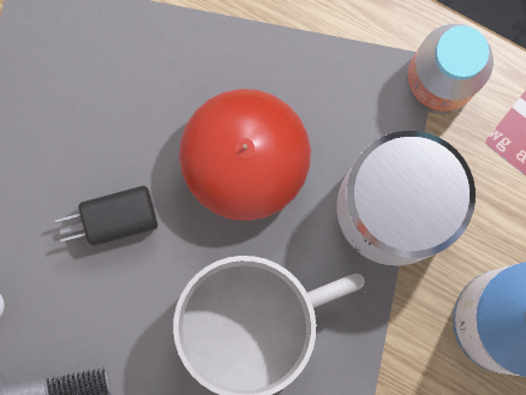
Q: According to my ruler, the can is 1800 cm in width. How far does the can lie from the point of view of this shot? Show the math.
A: 1800 cm can't be right, so I'll go by the picture.
Physical size ≈ 7.3 cm
Endpoints: (353, 164), (460, 235)
Apparent size = √((460 − 353)² + (235 − 164)²) = 128 px
Focal length ≈ 1690 px
Distance from the camera = focal length × physical size ÷ apparent size = 1690 × 7.3 ÷ 128 = 96.4 cm
